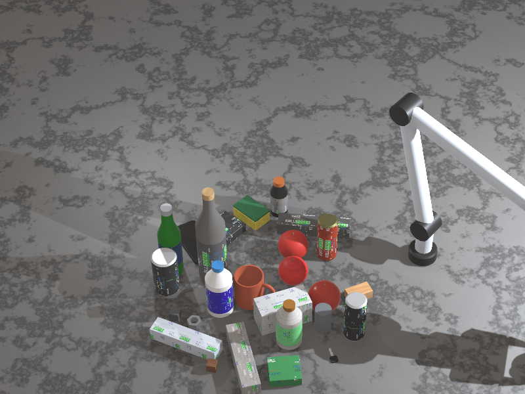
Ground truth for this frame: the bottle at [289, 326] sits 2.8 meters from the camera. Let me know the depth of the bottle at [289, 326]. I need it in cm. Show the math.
Distance from the camera = 280.0 cm (given)
There's nothing to calculate: the depth is 280.0 cm.
